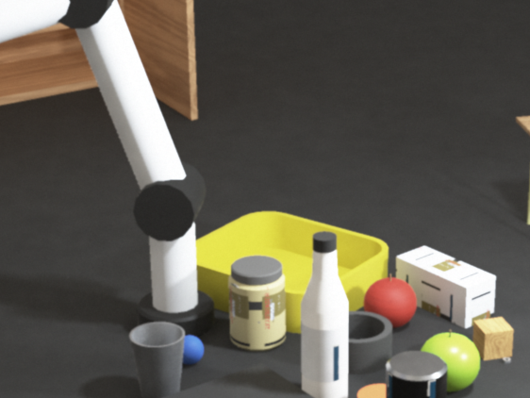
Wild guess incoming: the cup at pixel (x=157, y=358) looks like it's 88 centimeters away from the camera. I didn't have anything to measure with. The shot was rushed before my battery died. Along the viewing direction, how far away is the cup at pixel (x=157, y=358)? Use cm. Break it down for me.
Actual span: about 6.1 cm
Opposite edges: (136, 365), (182, 356)
Span in pixels = sqrt((182 - 136)^2 + (365 - 356)^2) = 47 px
Focal length: about 1540 px
Distance = focal length * actual span / span in pixels = 1540 * 6.1 / 47 = 199.9 cm
